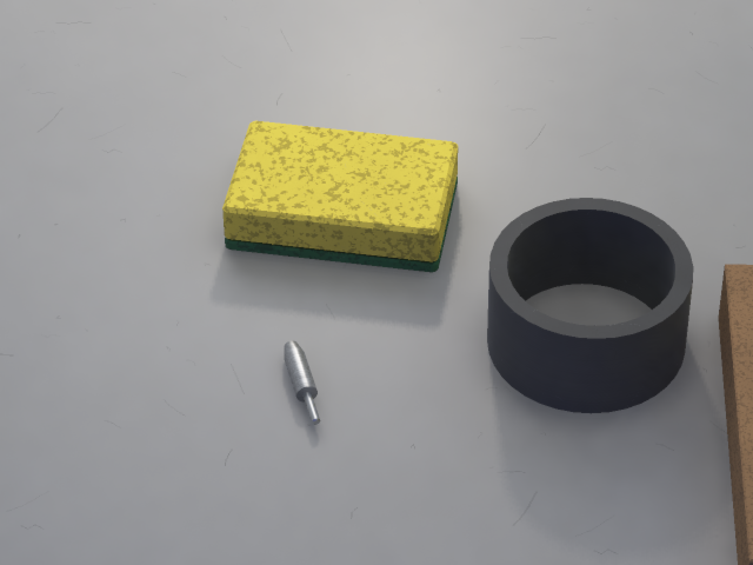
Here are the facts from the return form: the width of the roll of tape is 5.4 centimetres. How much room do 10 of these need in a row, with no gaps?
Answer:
54 centimetres.
